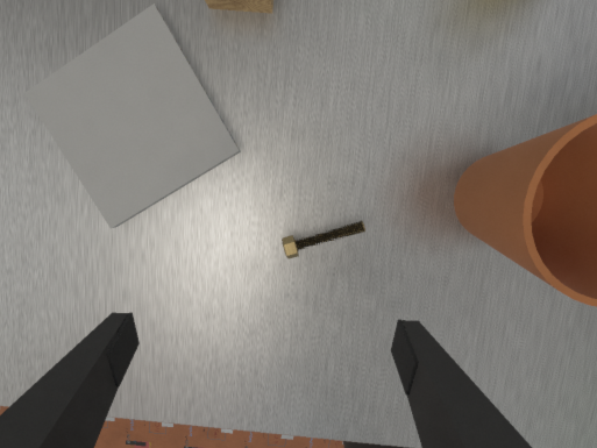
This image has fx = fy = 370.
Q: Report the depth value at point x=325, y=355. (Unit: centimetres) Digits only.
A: 25
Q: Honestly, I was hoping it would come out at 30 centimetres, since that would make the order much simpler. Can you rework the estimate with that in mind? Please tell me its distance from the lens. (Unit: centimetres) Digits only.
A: 25
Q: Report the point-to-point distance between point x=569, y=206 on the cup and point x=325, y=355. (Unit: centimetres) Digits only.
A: 17
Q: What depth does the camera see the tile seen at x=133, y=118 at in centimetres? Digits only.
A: 22
